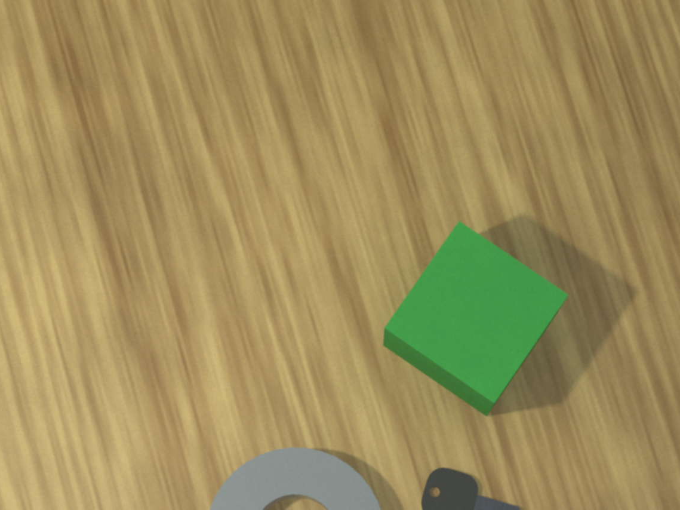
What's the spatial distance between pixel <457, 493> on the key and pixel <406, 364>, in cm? 5.3 cm.
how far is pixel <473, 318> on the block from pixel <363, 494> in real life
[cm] 7.8 cm.
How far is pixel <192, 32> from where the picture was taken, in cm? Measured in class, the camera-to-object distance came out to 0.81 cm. I think there's been a mix-up: it looks like 82.9 cm, not 0.81 cm.
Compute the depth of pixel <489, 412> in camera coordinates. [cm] 80.2 cm.
